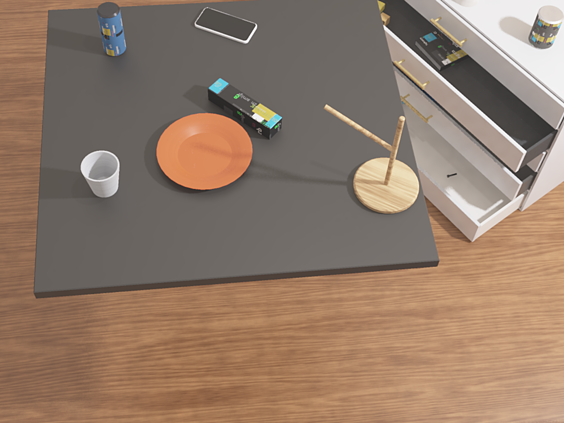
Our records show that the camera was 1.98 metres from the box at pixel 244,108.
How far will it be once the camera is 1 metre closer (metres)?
0.98 metres
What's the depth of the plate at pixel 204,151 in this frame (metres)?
1.96 metres
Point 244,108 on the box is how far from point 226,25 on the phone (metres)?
0.3 metres
